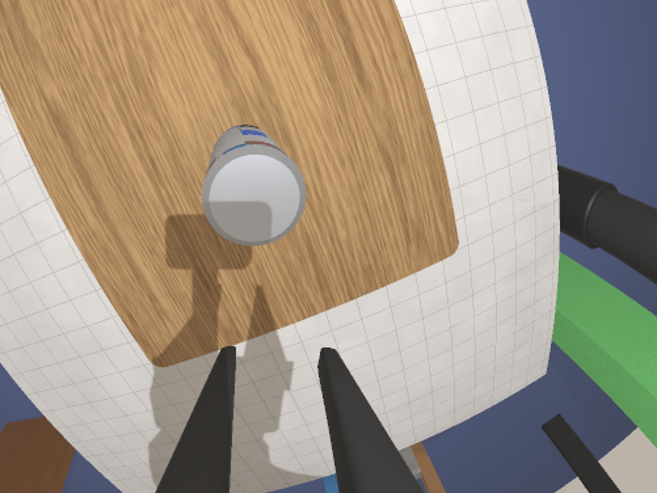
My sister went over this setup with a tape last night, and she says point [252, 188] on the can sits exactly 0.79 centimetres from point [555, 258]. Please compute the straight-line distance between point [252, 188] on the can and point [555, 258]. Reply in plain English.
I think there's been a mix-up: it looks like 43.5 centimetres, not 0.79 centimetres.

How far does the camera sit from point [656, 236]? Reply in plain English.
Roughly 30.5 centimetres from the viewpoint.

